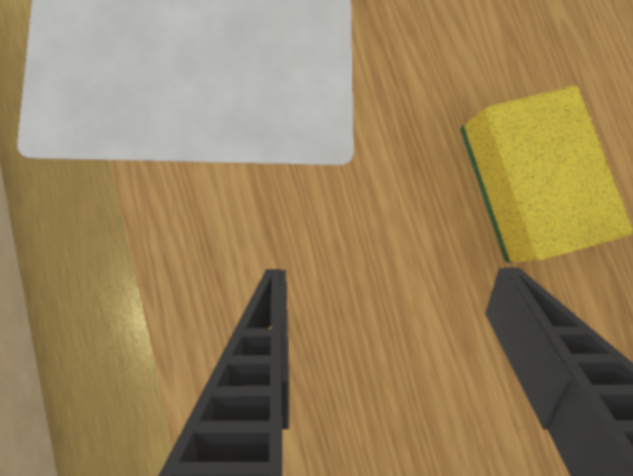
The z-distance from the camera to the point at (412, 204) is 33.9 centimeters.
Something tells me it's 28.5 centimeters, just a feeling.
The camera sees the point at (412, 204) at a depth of 33.9 centimeters.
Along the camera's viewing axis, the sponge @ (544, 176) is 31.1 centimeters out.
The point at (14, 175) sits 89.6 centimeters from the camera.
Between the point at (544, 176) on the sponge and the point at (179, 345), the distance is 25 centimeters.
